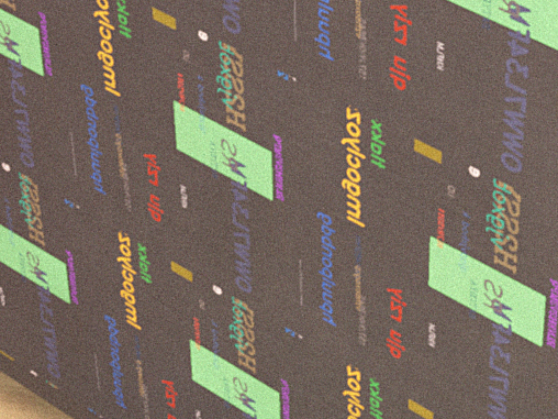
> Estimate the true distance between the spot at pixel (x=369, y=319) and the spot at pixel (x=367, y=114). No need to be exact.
About 0.07 m.
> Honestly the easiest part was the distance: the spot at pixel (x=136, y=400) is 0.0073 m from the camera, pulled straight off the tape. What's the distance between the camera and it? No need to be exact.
0.0073 m can't be right. It looks like about 0.7 m.
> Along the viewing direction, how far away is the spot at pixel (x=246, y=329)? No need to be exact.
About 0.63 m.
